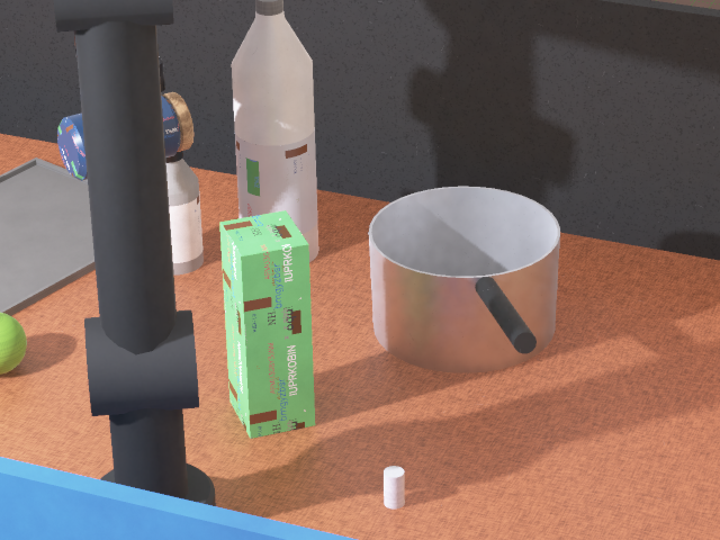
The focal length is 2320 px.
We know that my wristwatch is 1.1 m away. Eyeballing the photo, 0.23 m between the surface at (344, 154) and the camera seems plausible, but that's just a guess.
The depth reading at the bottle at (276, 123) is 2.5 m.
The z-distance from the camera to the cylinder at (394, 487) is 2.18 m.
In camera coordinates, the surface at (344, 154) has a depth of 2.87 m.
